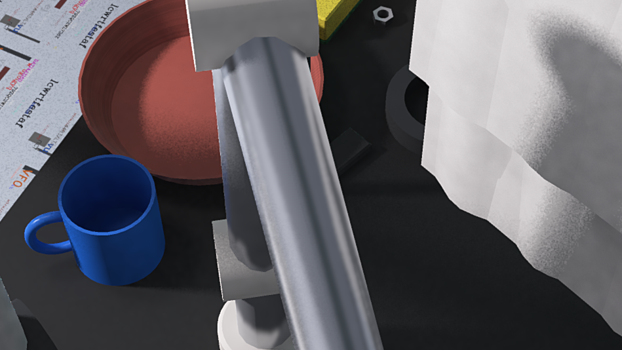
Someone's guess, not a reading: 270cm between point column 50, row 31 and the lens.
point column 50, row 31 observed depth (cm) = 210
